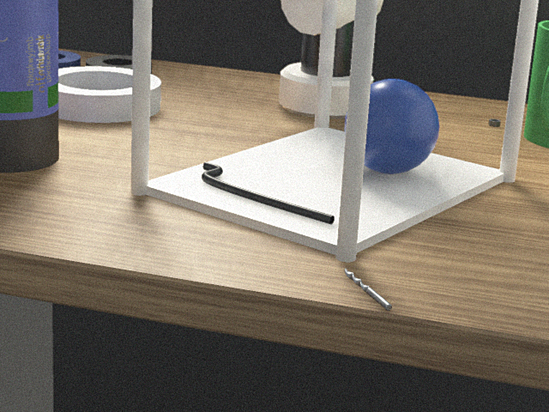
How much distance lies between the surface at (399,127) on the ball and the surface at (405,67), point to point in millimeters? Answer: 554 mm
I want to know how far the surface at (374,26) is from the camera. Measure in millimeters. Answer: 658 mm
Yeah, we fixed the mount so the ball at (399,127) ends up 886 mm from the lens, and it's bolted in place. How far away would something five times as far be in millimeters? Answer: 4430 mm
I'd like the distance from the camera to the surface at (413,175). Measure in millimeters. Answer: 931 mm
